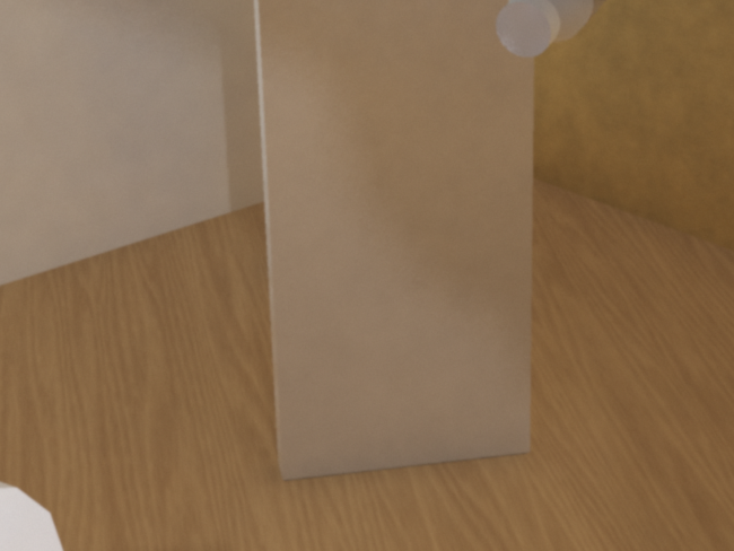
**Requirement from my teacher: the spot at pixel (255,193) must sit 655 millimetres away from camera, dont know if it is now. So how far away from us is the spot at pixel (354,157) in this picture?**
About 2295 millimetres

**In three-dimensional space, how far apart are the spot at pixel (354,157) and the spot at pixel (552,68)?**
About 1106 millimetres

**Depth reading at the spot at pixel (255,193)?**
About 3350 millimetres

